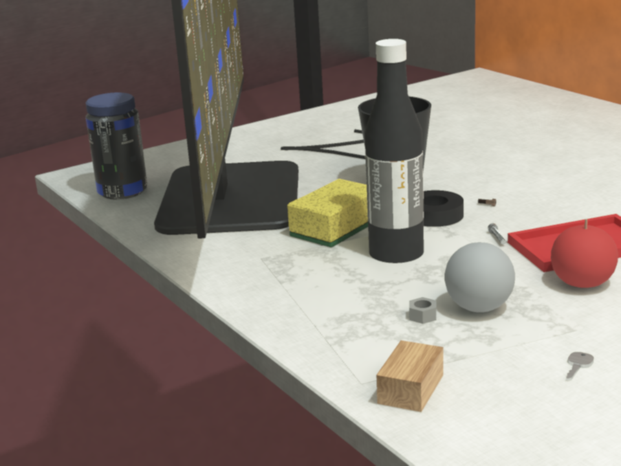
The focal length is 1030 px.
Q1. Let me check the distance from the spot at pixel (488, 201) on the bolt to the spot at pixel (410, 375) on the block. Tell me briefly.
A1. About 44.1 cm apart.

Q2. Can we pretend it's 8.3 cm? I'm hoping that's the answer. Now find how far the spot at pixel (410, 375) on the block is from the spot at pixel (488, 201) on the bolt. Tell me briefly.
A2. Somewhere around 44.1 cm.

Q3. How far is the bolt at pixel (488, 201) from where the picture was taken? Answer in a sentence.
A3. I'd estimate 122.7 cm.

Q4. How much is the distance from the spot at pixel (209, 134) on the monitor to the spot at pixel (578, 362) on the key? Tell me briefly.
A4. Straight line: 44 cm.

